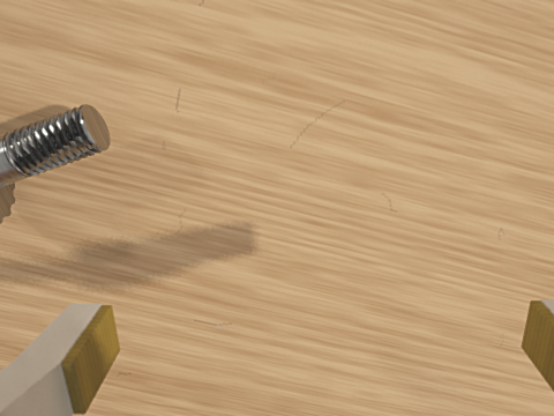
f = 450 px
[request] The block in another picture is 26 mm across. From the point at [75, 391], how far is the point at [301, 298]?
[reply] 112 mm
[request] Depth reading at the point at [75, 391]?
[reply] 86 mm
